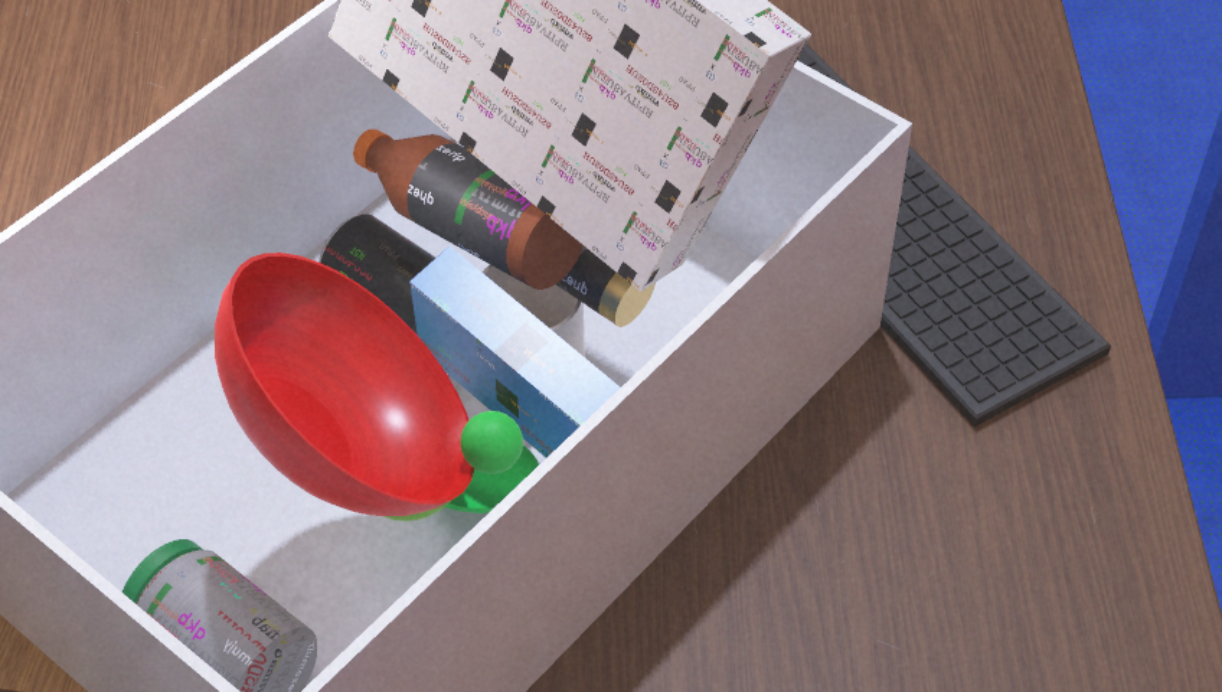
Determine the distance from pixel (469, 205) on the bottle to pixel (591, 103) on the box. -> Close to 0.14 metres.
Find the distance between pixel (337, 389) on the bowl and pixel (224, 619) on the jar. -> About 0.17 metres.
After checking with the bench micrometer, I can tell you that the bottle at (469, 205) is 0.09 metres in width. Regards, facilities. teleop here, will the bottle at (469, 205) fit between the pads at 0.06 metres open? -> No
